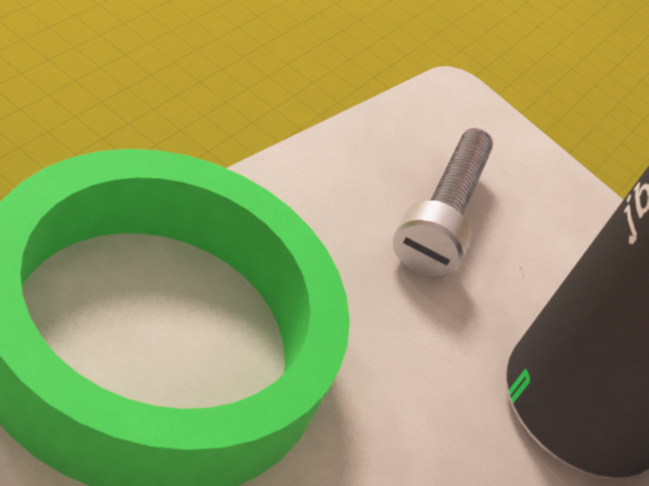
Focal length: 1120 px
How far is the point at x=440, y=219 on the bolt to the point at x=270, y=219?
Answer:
Somewhere around 5.7 centimetres.
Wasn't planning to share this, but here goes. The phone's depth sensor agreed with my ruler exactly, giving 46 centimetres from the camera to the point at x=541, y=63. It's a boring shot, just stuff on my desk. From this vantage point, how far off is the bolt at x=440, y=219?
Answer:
The depth is 34.2 centimetres.
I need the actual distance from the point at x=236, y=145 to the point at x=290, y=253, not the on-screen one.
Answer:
Straight line: 7.1 centimetres.
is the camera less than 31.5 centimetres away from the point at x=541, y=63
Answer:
no
